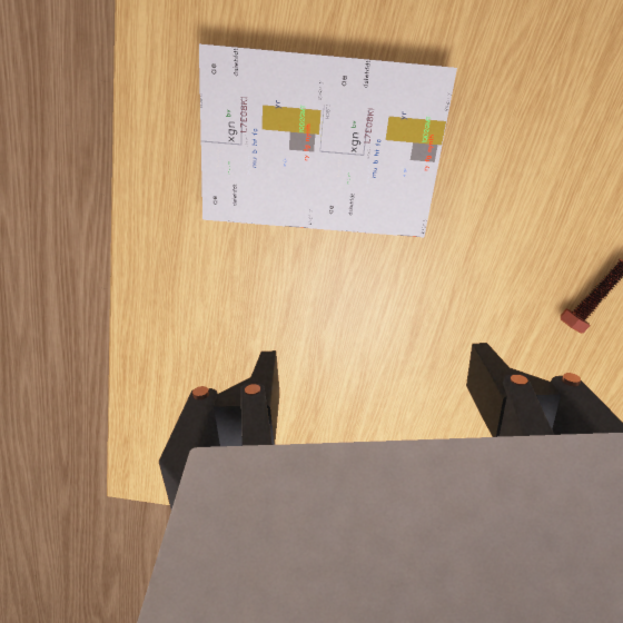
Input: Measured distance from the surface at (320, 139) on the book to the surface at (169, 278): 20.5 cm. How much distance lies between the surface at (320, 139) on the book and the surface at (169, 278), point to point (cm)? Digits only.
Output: 20.5
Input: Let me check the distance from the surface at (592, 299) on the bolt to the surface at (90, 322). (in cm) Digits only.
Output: 141.5
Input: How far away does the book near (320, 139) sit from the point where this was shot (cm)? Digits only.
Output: 39.2
